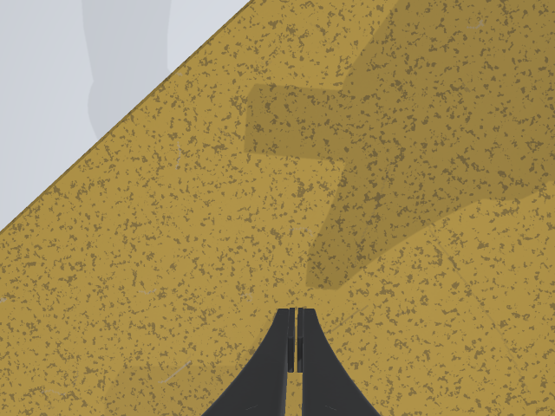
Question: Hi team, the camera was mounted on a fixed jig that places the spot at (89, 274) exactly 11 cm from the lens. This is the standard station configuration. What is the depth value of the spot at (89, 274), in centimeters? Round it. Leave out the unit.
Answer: 11

